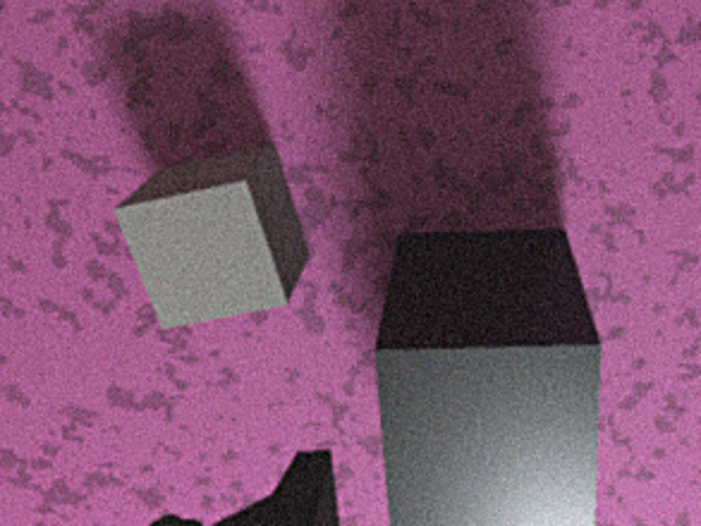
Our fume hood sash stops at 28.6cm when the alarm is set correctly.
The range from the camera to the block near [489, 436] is 19.8cm.
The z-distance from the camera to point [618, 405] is 27.5cm.
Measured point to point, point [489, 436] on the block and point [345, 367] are 9.2cm apart.
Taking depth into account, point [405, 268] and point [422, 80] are 5.5cm apart.
